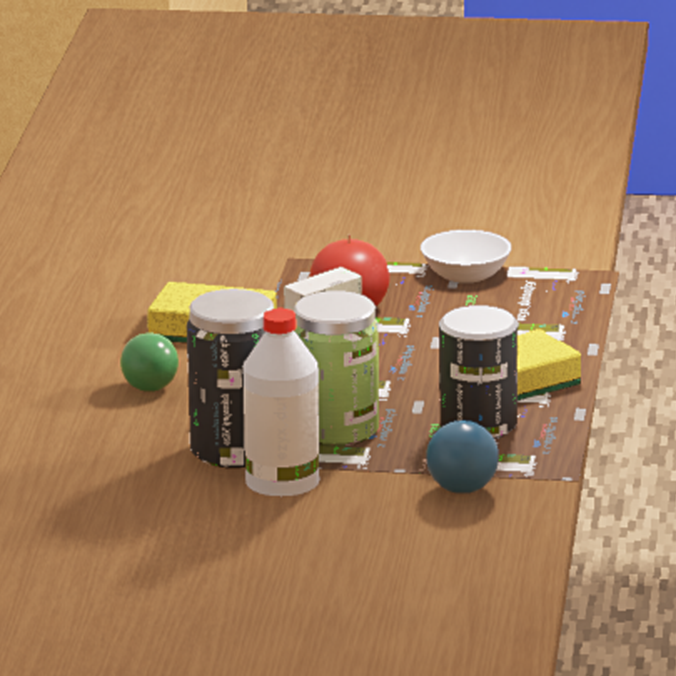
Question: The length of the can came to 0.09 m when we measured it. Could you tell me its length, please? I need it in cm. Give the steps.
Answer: Real size = 9.0 cm (from the question)
So the length is 9.0 cm.
